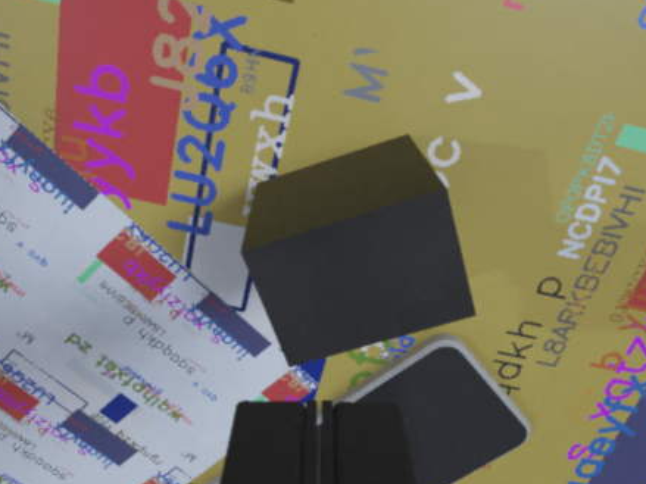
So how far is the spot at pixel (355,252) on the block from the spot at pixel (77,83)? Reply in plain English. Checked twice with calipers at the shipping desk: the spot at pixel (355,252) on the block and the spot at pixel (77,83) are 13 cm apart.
Straight line: 13 cm.
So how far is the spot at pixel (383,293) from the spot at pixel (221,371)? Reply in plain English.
It comes to 12 cm.
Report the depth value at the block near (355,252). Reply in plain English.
18 cm.
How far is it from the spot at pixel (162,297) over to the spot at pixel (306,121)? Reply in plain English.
Straight line: 10 cm.
